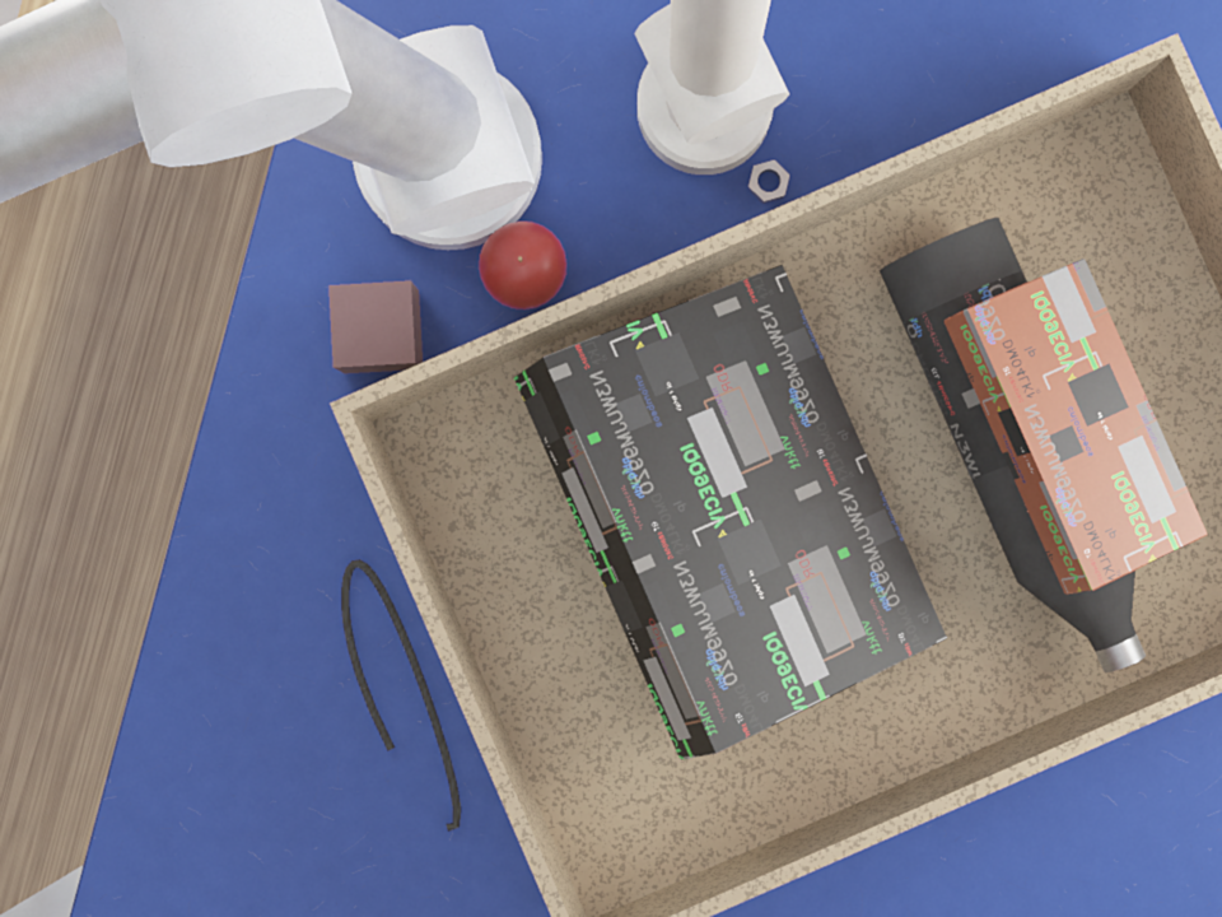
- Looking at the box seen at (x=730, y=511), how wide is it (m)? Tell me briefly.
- I'd estimate 0.2 m.
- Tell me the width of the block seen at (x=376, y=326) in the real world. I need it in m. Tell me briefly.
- Around 0.06 m, I'd say.
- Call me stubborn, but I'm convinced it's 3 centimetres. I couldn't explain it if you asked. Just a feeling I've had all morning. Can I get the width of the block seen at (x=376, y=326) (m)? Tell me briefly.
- Approximately 0.06 m.
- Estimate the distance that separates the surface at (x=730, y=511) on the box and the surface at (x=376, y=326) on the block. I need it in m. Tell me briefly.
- It's about 0.27 m.
